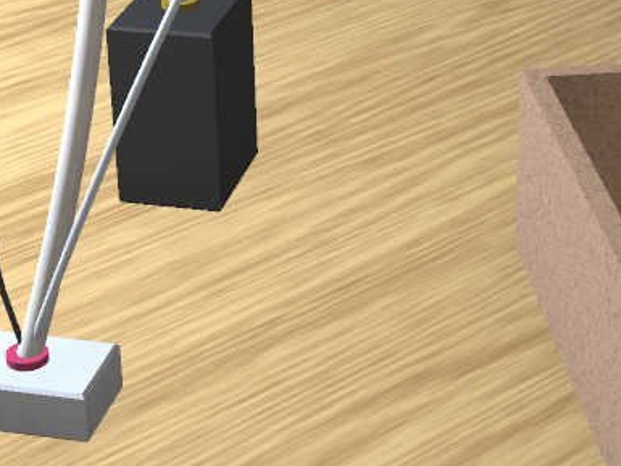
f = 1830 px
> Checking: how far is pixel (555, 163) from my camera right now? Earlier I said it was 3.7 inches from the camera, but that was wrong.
~39.8 inches
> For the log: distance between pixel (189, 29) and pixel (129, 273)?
~6.1 inches
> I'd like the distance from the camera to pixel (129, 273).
~44.4 inches
